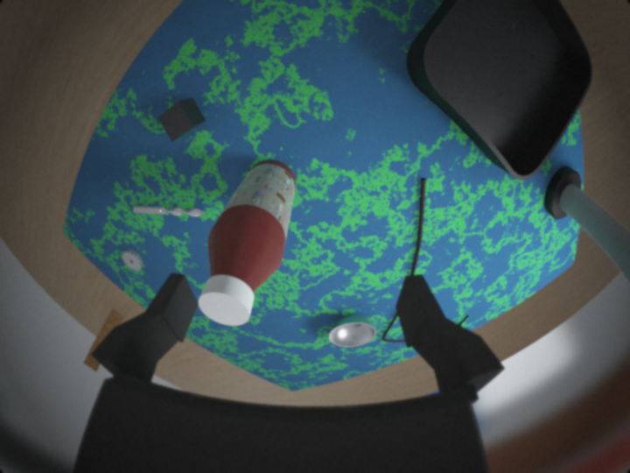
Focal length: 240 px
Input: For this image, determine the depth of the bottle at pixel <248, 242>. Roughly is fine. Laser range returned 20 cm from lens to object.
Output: The depth is 20 cm.
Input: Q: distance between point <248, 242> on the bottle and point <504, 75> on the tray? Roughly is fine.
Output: I get 44 cm.
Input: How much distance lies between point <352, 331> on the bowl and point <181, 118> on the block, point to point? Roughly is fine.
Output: 58 cm
